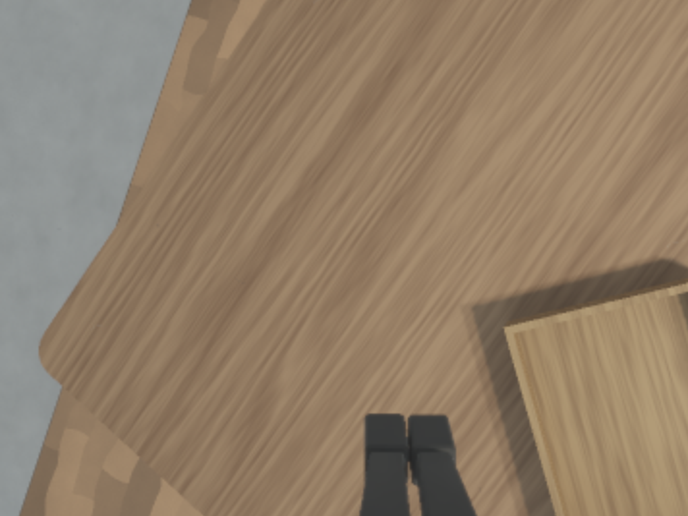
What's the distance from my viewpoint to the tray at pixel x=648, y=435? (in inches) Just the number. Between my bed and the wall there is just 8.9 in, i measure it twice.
15.4

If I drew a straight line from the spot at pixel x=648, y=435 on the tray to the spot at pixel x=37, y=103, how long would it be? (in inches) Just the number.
48.3

